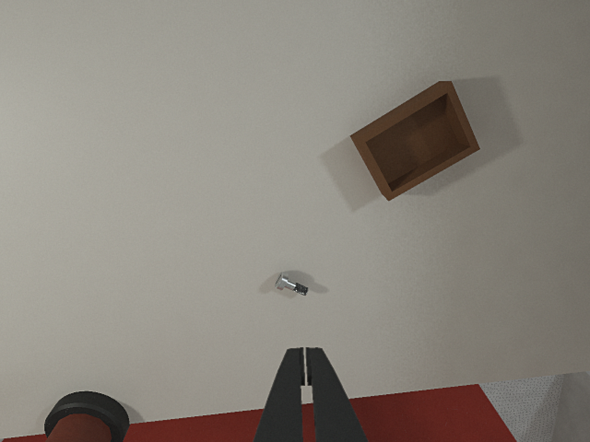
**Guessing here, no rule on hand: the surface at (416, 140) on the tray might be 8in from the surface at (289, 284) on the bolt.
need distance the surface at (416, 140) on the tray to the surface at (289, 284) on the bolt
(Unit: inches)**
7.4in.

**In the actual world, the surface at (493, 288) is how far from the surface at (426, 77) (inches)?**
9.5in.

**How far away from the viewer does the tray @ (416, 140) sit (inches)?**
13.4in.

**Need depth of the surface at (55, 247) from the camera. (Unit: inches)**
14.4in.

